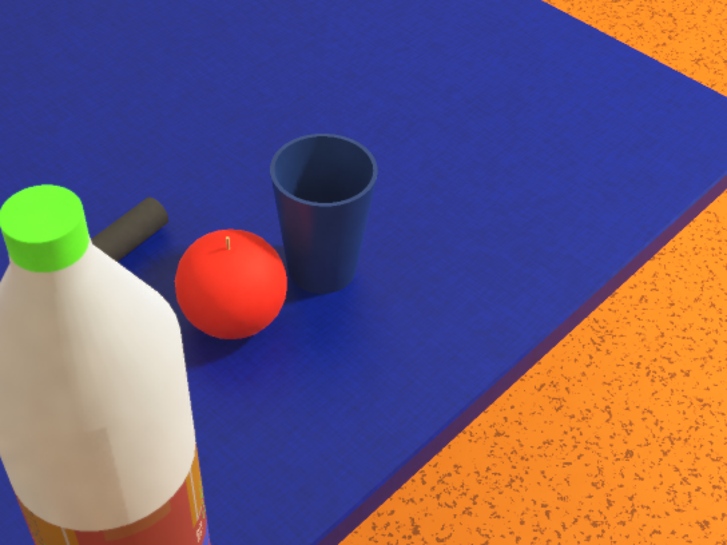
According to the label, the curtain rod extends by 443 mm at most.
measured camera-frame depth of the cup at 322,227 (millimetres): 723
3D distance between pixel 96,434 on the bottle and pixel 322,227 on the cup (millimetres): 322
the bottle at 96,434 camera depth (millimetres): 425
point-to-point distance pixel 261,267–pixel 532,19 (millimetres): 456
